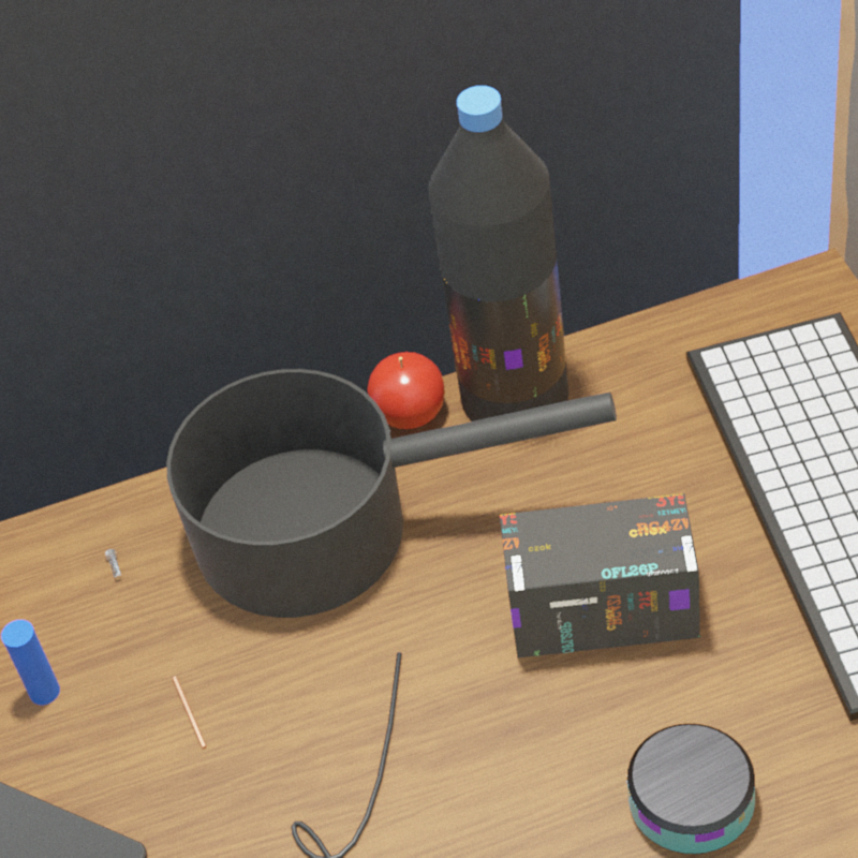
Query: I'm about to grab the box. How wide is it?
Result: approx. 0.4 feet
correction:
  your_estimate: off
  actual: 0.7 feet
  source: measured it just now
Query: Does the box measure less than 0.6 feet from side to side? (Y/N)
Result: N
